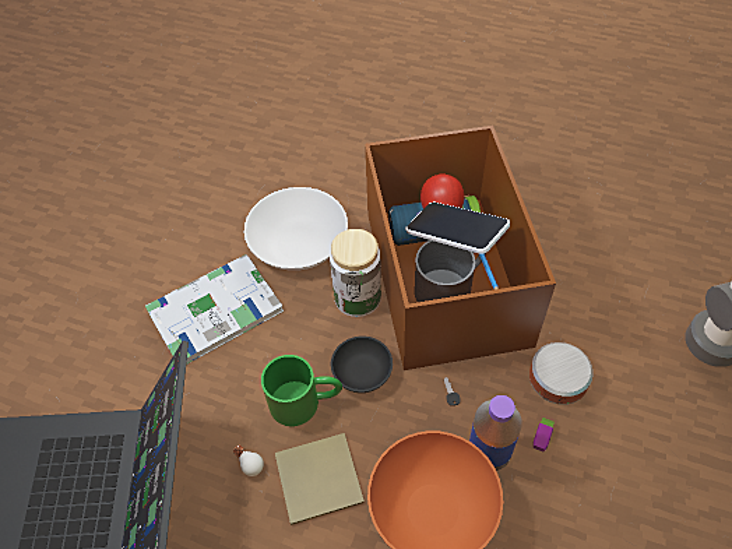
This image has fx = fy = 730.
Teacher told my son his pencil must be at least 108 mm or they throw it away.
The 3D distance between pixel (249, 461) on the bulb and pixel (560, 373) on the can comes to 442 mm.
